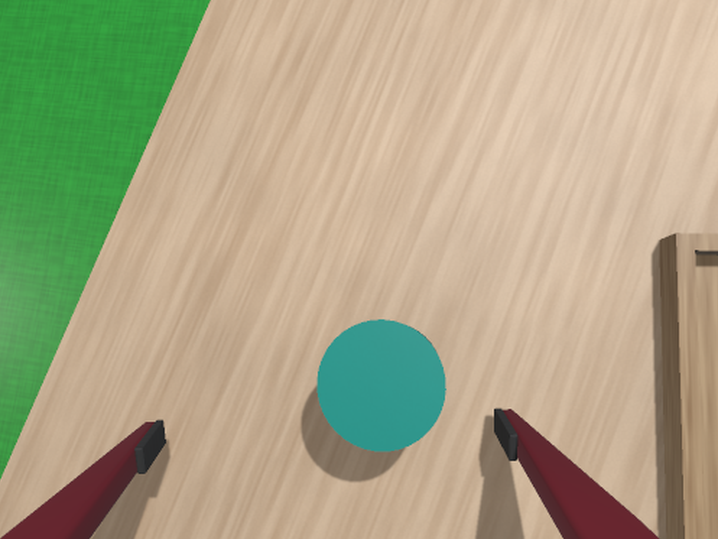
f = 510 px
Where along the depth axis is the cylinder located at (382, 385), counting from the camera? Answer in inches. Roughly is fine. Approximately 5 in
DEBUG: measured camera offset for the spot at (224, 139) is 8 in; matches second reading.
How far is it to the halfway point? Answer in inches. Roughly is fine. 4 in
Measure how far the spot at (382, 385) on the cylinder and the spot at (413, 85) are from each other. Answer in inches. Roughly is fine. Approximately 5 in
